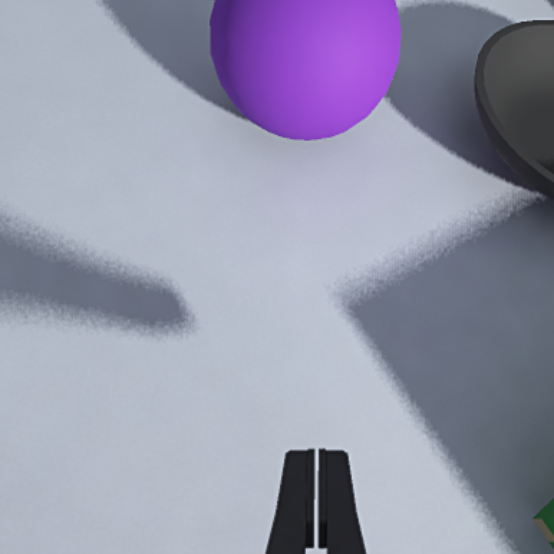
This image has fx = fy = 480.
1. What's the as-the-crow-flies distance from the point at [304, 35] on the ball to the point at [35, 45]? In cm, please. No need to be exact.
11cm
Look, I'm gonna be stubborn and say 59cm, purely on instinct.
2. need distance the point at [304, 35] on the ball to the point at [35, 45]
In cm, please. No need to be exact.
That's roughly 11cm.
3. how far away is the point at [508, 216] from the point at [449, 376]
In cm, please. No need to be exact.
Around 6cm, point to point.
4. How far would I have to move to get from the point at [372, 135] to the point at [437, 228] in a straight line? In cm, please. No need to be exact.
It's about 4cm.
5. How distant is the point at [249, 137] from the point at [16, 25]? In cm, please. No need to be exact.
Just about 9cm.
